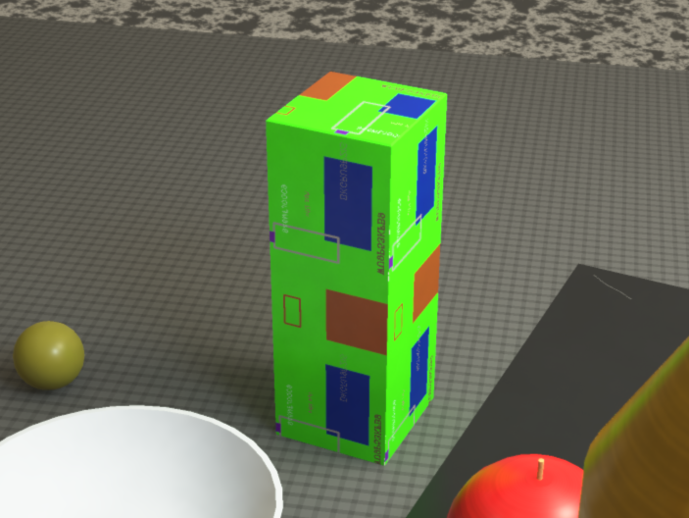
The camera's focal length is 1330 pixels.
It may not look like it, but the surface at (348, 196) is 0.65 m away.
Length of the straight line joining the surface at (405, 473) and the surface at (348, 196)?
~0.163 m
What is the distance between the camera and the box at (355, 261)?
~0.666 m
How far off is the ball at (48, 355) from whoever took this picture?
~0.76 m
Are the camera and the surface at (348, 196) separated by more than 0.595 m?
yes
